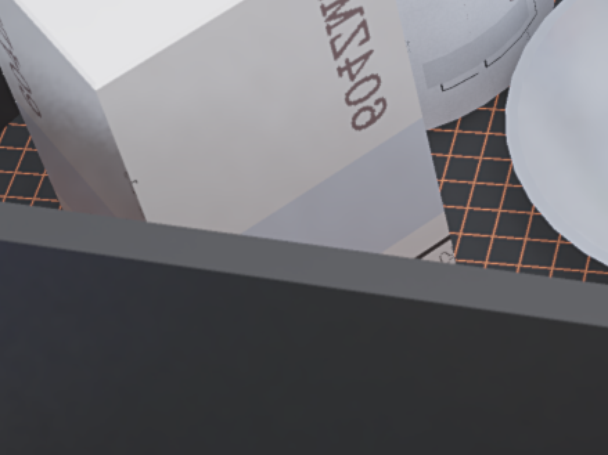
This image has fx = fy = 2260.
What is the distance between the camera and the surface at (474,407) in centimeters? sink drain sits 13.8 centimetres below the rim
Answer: 35.1 centimetres
